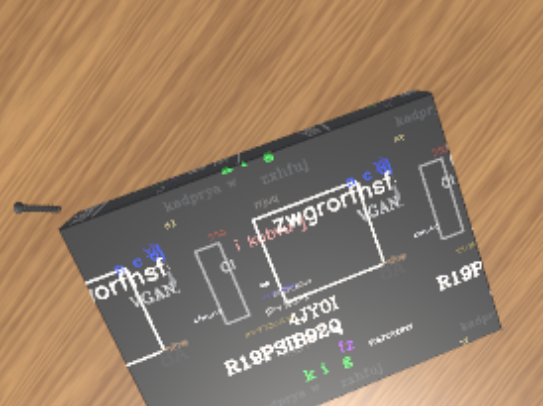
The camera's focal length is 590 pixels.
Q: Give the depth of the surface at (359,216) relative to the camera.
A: 0.235 m
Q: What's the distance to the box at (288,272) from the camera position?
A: 0.239 m
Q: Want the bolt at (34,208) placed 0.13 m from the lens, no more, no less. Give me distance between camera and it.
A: 0.254 m
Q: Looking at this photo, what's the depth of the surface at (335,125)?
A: 0.231 m
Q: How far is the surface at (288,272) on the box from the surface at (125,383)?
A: 0.096 m
